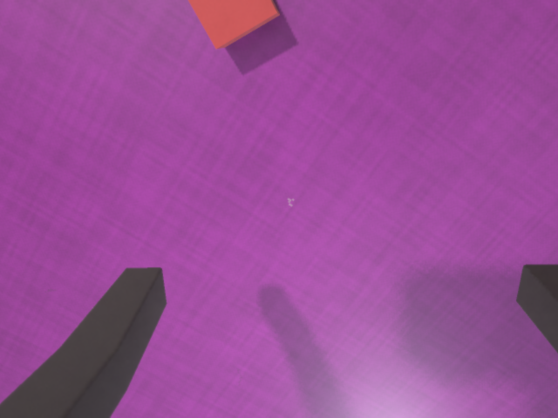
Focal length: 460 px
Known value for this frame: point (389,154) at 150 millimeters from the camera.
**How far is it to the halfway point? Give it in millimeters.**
75

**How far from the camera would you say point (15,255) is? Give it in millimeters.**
172

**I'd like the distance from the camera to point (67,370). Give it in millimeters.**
72

